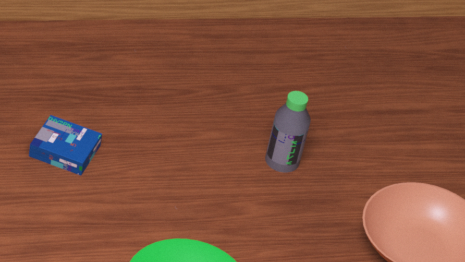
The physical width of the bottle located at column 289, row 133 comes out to 0.05 metres.
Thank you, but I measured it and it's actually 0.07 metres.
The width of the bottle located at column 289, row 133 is 0.07 metres.
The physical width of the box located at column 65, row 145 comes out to 0.12 metres.
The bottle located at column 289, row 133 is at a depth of 3.22 metres.
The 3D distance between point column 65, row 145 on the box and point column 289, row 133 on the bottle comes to 0.44 metres.
